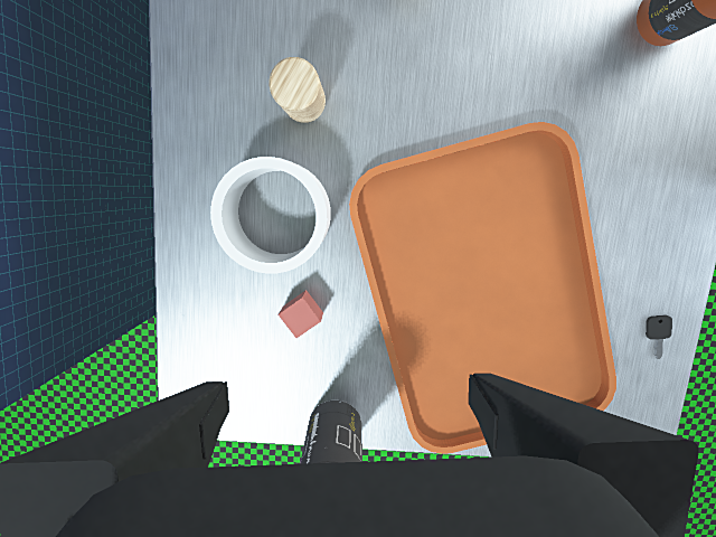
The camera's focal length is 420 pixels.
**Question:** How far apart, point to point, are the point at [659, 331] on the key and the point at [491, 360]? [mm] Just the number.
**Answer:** 162

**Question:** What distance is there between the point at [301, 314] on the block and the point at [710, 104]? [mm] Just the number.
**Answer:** 404

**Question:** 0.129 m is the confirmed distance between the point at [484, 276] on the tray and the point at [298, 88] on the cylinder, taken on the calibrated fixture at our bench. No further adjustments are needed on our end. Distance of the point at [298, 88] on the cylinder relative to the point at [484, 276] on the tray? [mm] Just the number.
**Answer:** 129

